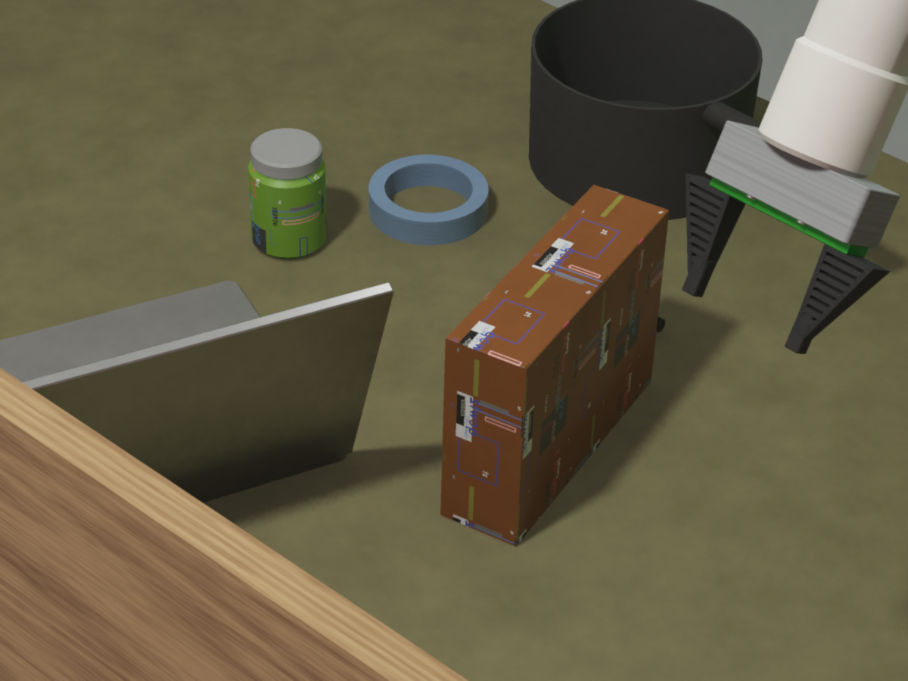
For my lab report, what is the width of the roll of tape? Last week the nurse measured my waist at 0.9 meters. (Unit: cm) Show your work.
Depth ≈ 180.9 cm
Endpoints: (368, 200), (487, 200)
Span in the image = 487 - 368 = 119 px
Focal length ≈ 2130 px
Physical span = depth · span in the image / focal length = 180.9 · 119 / 2130 = 10.1 cm
